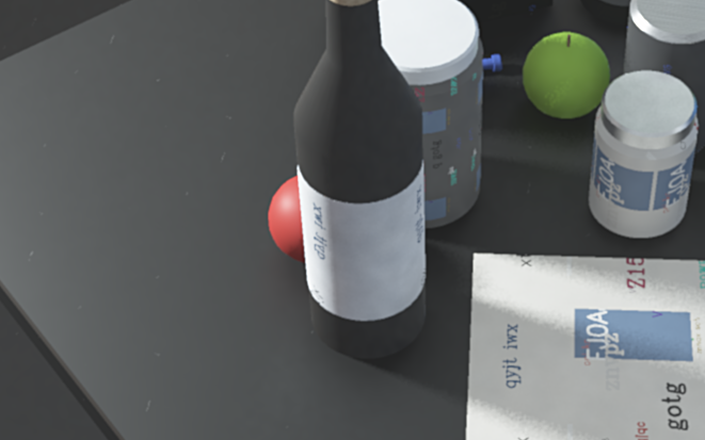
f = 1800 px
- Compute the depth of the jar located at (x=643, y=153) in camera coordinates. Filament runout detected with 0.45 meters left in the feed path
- 1.167 meters.
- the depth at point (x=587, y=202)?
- 1.256 meters.
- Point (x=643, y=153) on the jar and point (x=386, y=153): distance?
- 0.216 meters.
